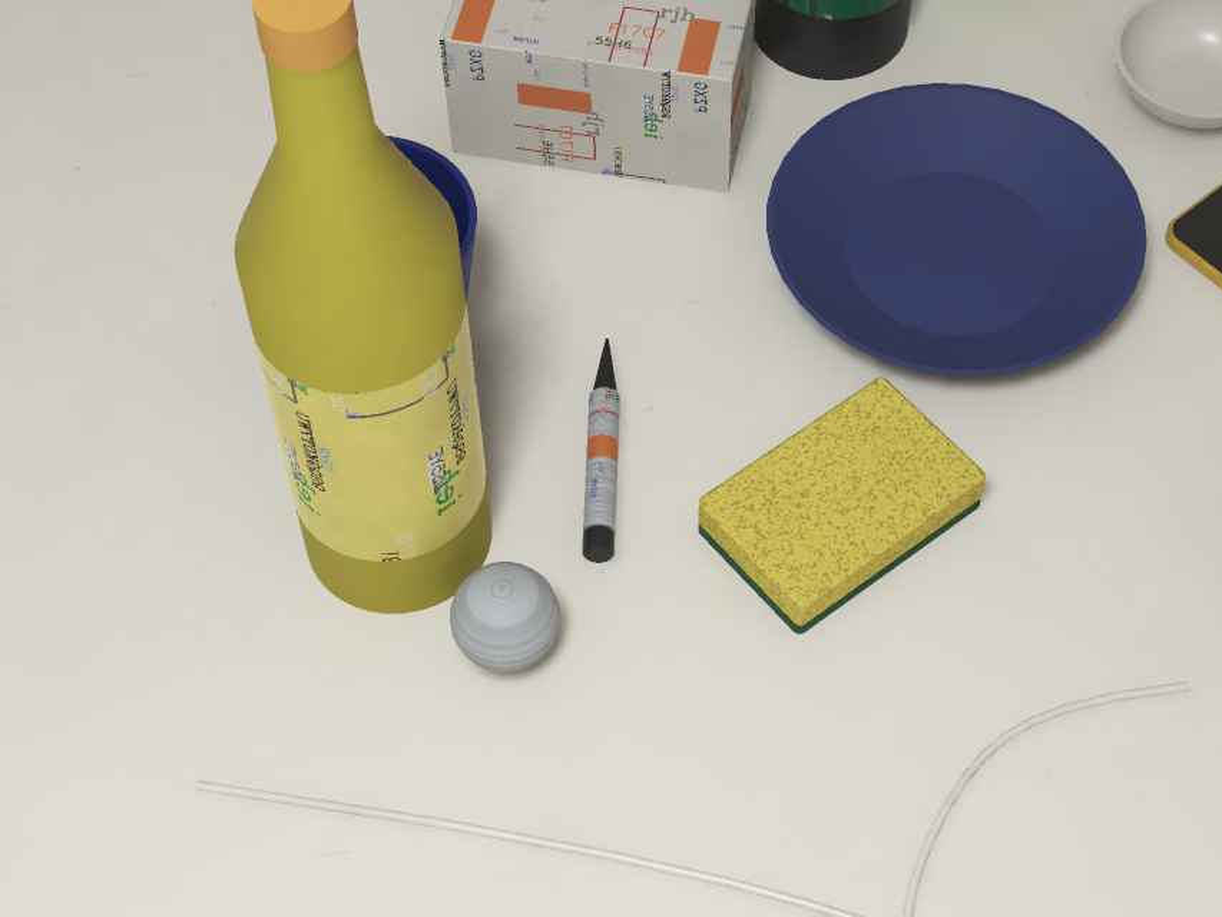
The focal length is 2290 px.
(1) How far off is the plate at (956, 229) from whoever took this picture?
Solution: 102.3cm
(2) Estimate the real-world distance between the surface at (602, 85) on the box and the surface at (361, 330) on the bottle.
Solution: 27.2cm
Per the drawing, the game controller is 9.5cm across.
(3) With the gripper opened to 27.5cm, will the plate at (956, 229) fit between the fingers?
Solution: yes
